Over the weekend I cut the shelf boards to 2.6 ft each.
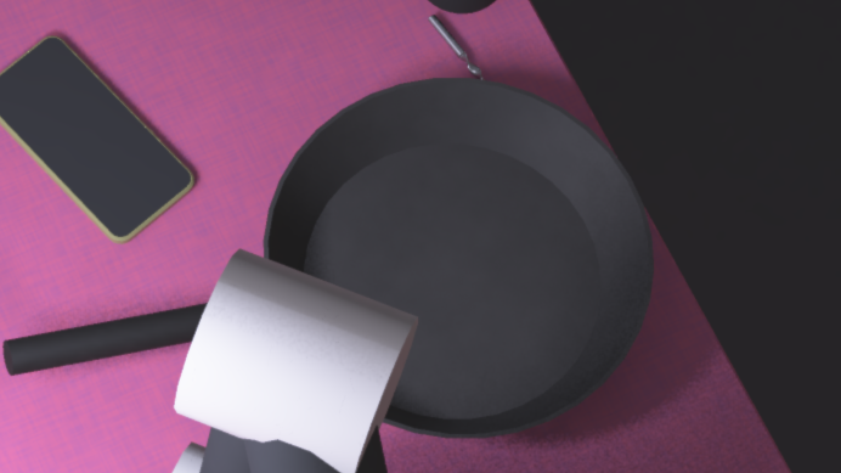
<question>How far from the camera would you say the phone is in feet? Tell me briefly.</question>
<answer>The z-distance from the camera to the phone is 6.6 ft.</answer>
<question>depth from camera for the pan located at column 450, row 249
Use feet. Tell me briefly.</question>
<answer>The camera is separated from the pan located at column 450, row 249 by 6.5 ft.</answer>
